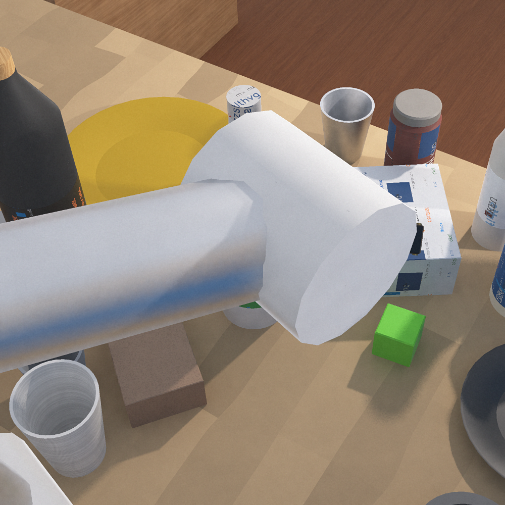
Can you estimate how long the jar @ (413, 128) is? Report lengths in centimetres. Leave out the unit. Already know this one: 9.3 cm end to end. 9.3
